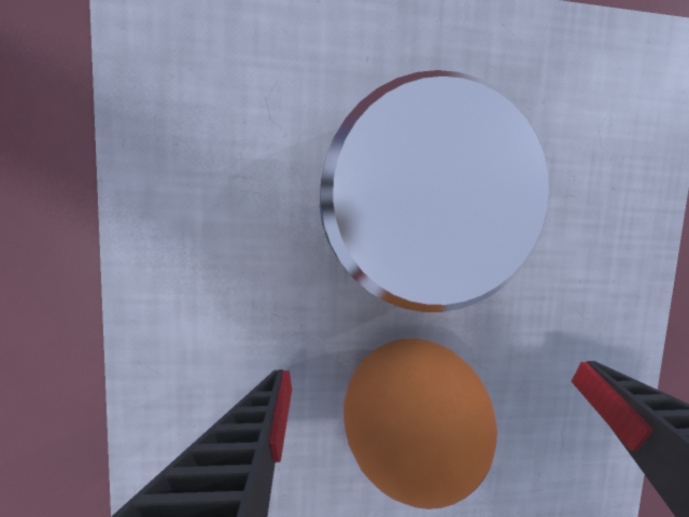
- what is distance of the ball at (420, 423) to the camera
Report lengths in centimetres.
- 8.8 centimeters
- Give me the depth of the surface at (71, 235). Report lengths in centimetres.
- 12.2 centimeters
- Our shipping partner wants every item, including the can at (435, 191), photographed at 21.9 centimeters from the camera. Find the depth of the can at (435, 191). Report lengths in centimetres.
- 9.8 centimeters
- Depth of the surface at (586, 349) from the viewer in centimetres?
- 15.1 centimeters
